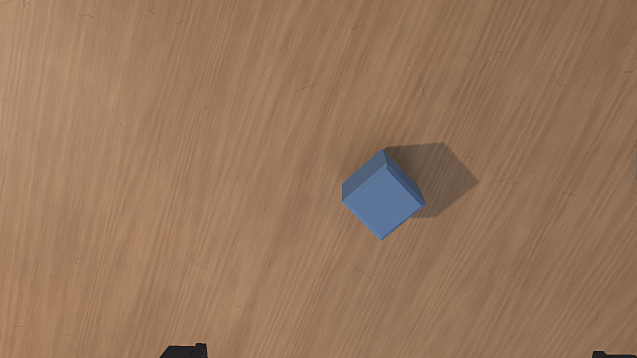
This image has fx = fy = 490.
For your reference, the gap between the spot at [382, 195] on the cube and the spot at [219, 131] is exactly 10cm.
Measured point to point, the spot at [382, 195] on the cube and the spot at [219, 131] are 10cm apart.
